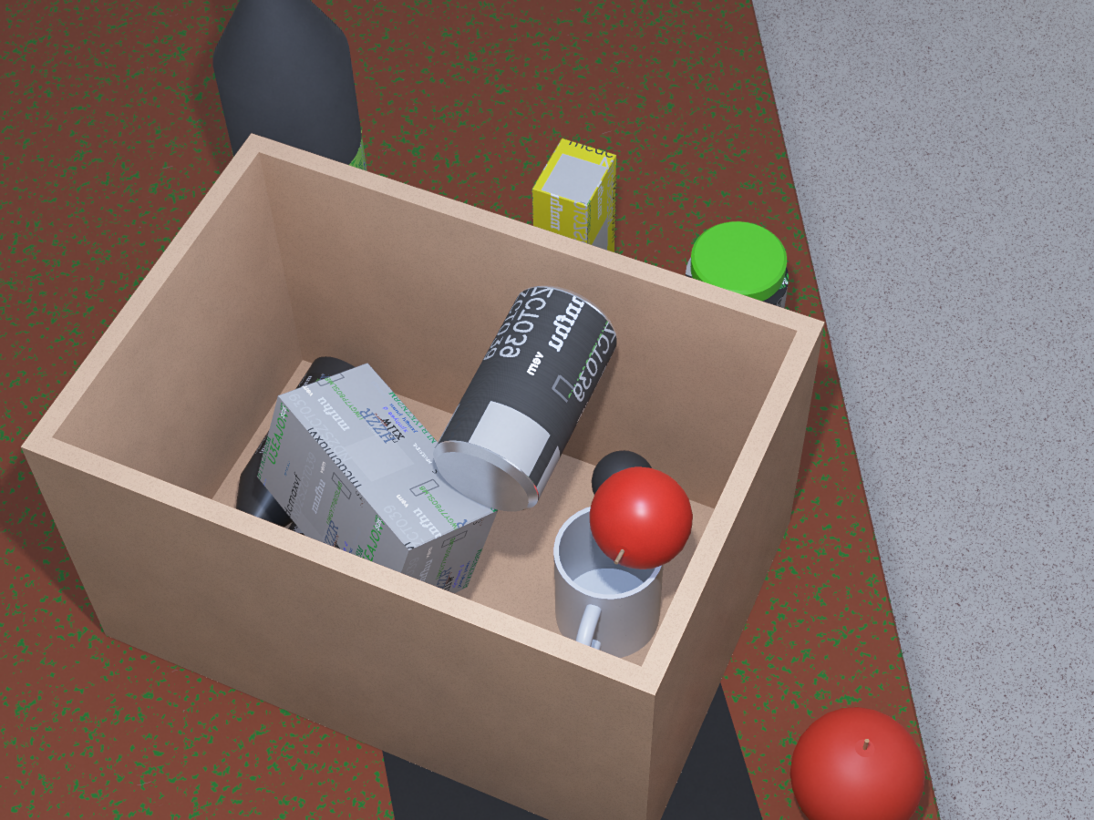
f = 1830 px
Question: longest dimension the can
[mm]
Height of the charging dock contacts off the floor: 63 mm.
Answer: 134 mm.

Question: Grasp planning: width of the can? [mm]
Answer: 65 mm.

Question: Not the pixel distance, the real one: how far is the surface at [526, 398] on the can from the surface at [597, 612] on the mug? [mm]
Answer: 164 mm.

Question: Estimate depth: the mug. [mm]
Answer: 1118 mm.

